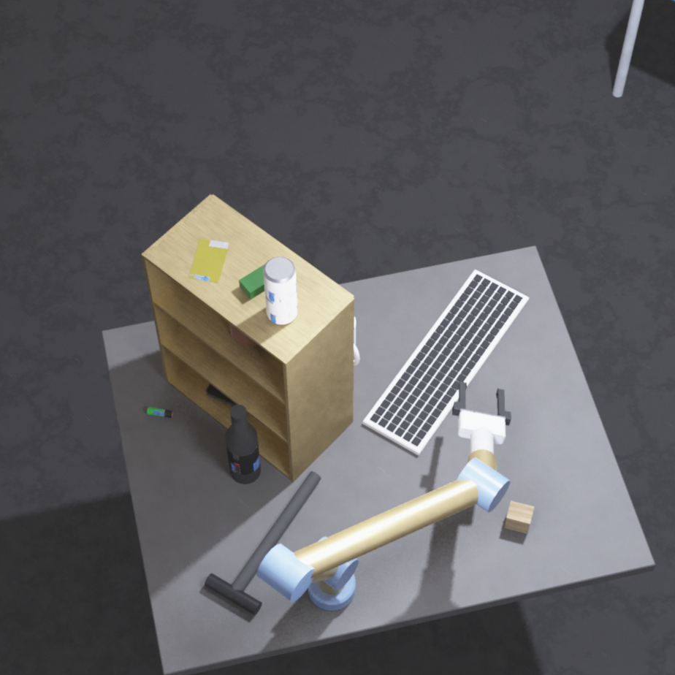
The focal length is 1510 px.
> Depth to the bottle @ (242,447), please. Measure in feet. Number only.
9.2
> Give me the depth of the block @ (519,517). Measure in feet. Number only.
9.3
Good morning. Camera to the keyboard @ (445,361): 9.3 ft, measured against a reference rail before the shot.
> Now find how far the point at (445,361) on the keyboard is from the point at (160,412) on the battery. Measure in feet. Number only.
1.8
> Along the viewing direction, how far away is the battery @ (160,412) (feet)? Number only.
9.1
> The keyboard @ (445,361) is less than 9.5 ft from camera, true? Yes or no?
Yes
